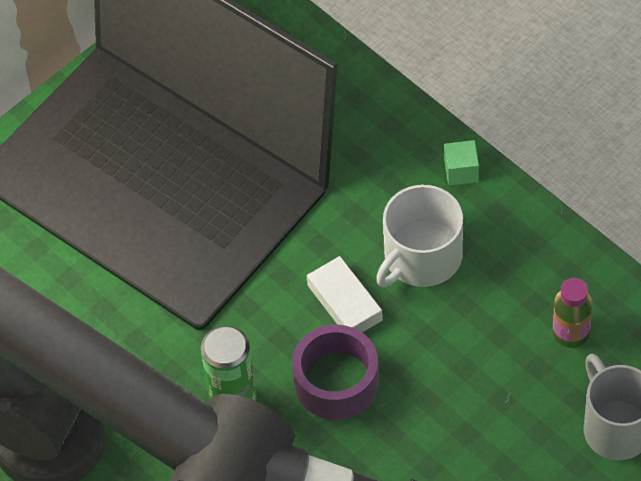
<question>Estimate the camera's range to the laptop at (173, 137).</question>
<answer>3.16 m</answer>
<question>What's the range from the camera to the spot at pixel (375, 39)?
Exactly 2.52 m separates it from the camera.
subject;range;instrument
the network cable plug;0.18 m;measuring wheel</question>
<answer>2.52 m</answer>
